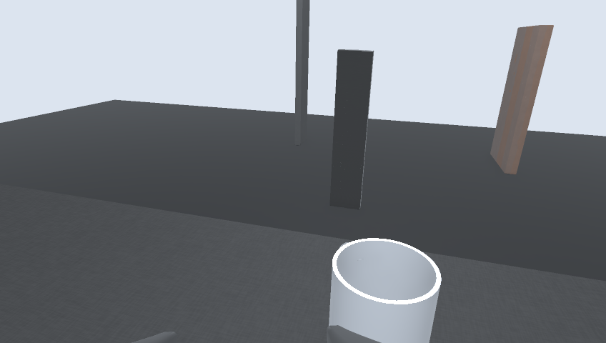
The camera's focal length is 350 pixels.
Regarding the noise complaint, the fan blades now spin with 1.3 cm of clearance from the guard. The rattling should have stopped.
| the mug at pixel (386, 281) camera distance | 28.6 cm. |
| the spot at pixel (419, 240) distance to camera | 186.2 cm. |
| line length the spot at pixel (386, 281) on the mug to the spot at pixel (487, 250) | 176.3 cm. |
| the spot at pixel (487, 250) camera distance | 178.4 cm. |
